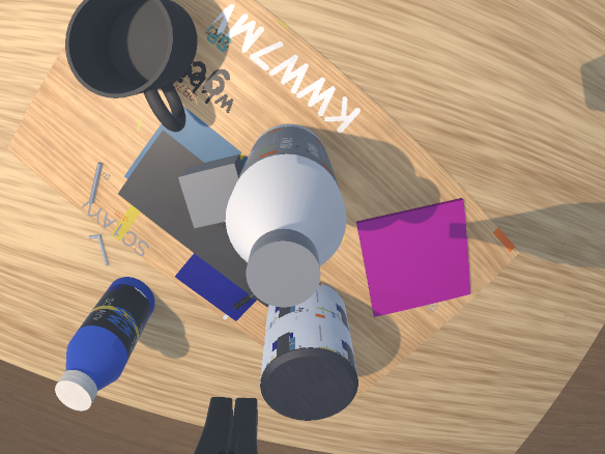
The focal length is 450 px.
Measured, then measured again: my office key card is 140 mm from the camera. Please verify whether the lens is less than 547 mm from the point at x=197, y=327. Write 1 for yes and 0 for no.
1
